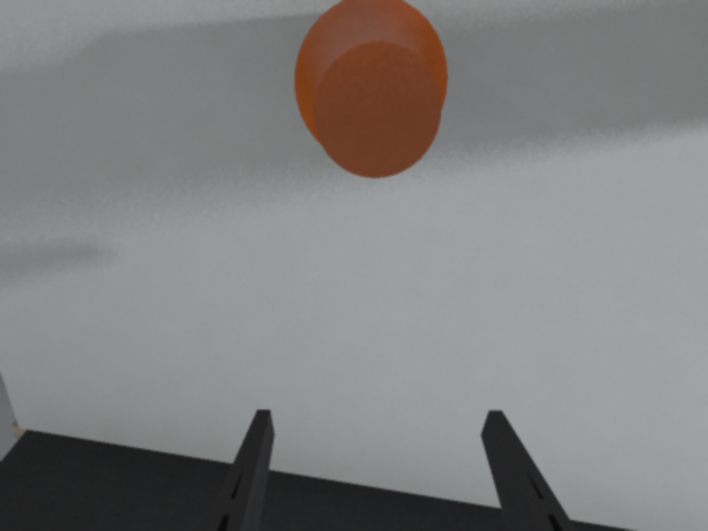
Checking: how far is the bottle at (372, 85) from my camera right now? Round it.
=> That's 8 cm.
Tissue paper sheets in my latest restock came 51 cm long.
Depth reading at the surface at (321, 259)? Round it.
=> Its depth is about 29 cm.
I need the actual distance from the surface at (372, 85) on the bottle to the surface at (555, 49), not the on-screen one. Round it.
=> I get 19 cm.
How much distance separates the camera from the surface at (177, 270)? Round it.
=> Approximately 30 cm.
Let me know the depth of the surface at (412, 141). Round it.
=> It's roughly 9 cm from the lens.
